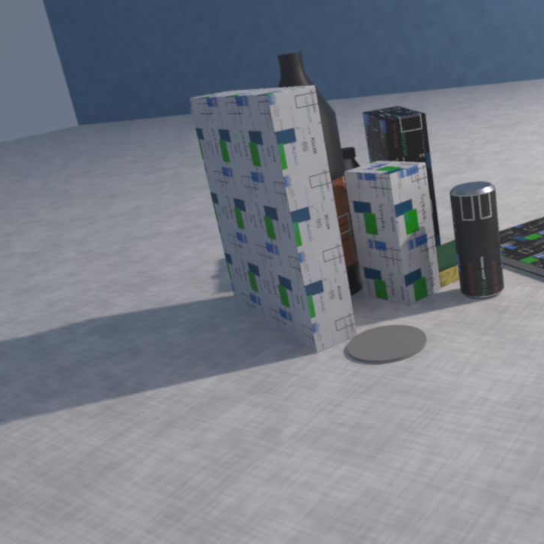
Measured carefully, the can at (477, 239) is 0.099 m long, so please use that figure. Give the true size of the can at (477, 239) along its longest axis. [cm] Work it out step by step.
Actual size ≈ 9.9 cm (as stated)
No estimate is needed, so the answer is 9.9 cm.
